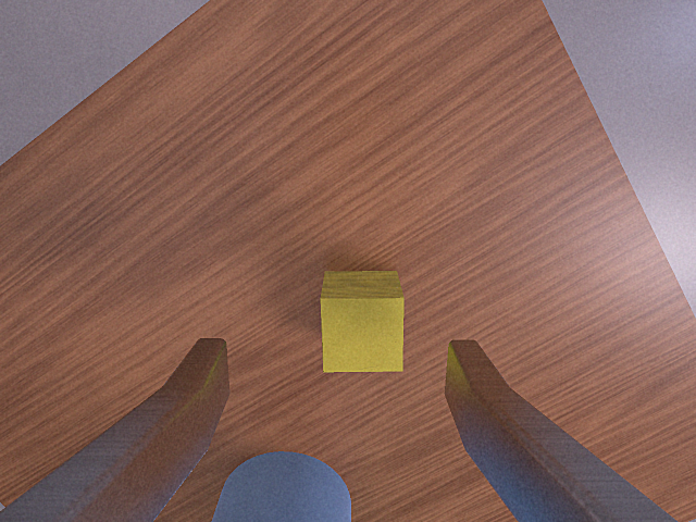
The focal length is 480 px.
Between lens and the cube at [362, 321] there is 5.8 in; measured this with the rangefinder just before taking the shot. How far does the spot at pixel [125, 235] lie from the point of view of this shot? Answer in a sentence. In camera coordinates, the spot at pixel [125, 235] has a depth of 6.5 in.
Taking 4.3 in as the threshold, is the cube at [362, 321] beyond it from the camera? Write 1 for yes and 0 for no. 1
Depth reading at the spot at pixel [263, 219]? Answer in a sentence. The distance from the camera to the spot at pixel [263, 219] is 6.4 in.
